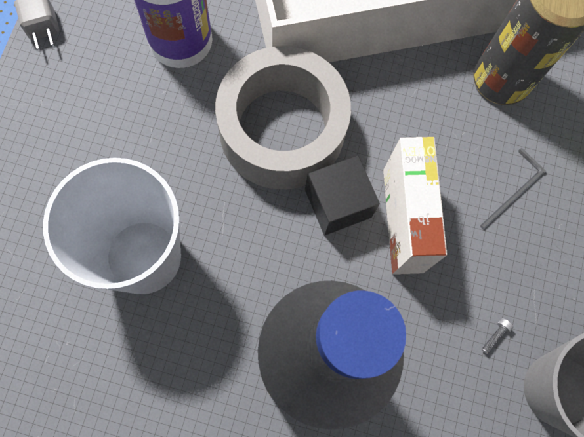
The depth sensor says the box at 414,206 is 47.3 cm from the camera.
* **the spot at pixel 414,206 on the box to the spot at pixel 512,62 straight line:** 14.8 cm
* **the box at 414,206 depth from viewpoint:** 47.3 cm
